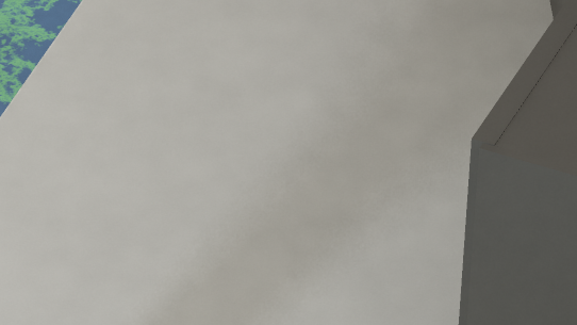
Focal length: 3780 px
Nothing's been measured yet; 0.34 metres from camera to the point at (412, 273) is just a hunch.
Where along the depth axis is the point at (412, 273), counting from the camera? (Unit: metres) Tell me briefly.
The distance between the lens and the point at (412, 273) is 1.81 meters.
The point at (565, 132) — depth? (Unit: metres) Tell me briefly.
The range from the camera to the point at (565, 132) is 1.39 meters.
